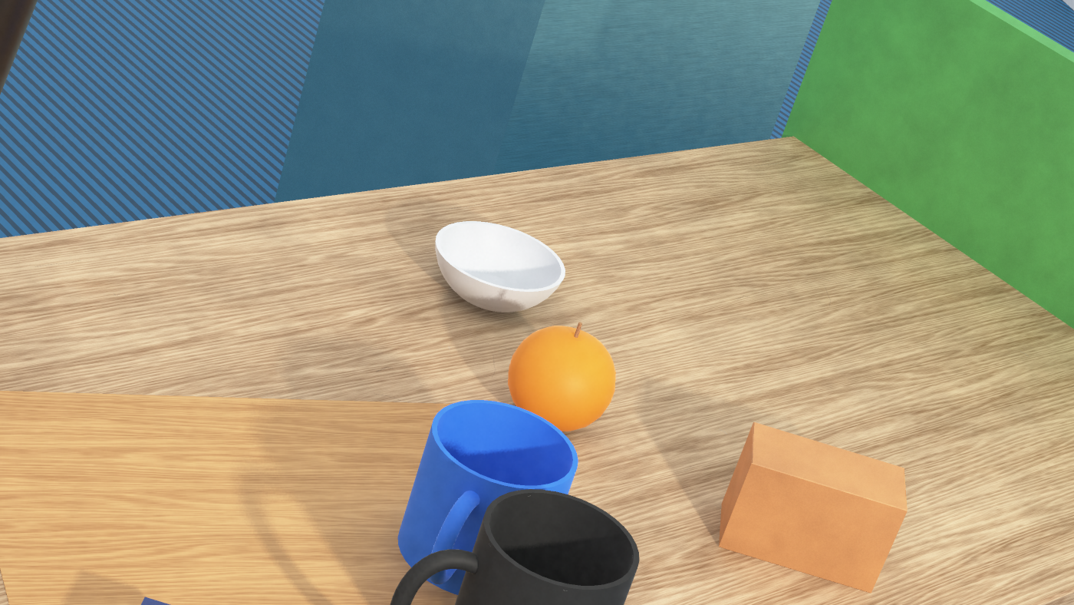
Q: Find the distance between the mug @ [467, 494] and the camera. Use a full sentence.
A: Along the camera's viewing axis, the mug @ [467, 494] is 118 cm out.
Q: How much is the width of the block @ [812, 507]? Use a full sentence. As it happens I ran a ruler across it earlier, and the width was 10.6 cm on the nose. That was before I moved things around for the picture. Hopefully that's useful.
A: Width-wise, the block @ [812, 507] comes in at 10.6 cm.
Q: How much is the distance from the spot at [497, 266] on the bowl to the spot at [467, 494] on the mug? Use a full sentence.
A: The distance from the spot at [497, 266] on the bowl to the spot at [467, 494] on the mug is 39.3 cm.
